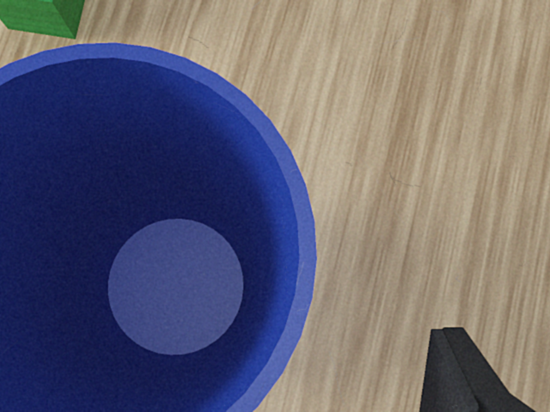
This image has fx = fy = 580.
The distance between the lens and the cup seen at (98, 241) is 185 millimetres.
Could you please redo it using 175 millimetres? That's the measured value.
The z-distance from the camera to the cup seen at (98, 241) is 175 millimetres.
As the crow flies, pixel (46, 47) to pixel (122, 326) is 106 millimetres.
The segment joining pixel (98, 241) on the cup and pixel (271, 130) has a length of 96 millimetres.
